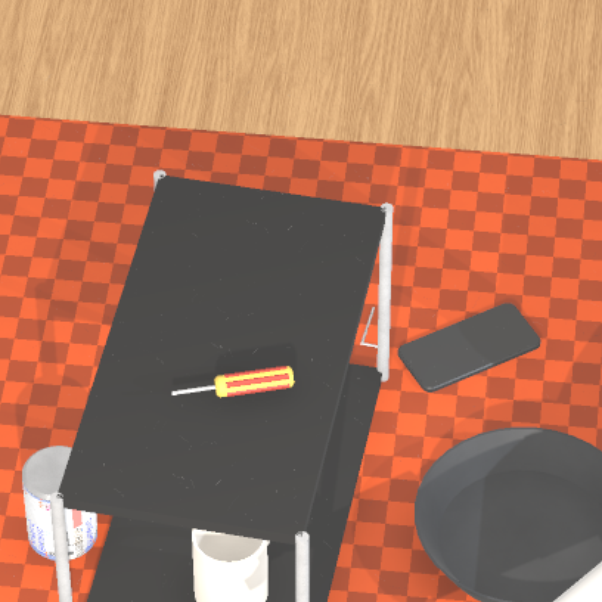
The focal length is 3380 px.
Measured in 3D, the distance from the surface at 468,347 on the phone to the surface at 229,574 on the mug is 0.47m.
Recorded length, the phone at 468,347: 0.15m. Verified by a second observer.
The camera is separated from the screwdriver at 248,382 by 3.37m.
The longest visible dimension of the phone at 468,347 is 0.15m.
